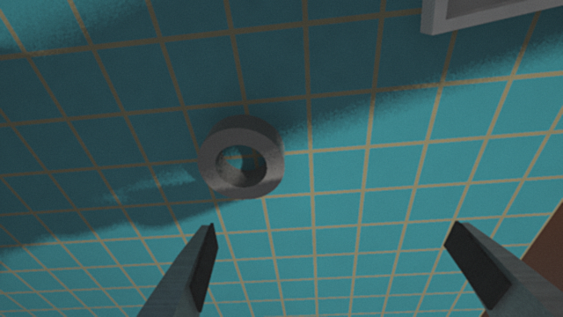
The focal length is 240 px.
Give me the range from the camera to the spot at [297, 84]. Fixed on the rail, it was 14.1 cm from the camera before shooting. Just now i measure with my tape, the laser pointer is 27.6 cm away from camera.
14.1 cm
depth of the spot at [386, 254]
22.5 cm
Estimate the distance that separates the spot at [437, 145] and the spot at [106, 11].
20.6 cm
